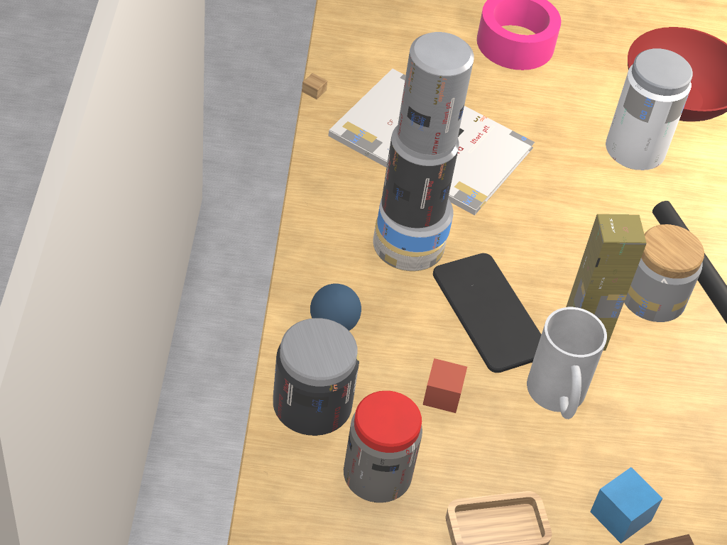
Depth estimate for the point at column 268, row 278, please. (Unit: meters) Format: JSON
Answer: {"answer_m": 2.41}
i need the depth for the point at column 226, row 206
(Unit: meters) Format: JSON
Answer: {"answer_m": 2.51}
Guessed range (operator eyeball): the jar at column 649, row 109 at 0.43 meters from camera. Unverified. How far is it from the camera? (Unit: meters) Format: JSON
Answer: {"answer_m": 1.69}
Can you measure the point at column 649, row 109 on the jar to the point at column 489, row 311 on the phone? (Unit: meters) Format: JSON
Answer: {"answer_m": 0.33}
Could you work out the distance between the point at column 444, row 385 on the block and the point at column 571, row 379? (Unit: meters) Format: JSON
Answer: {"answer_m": 0.13}
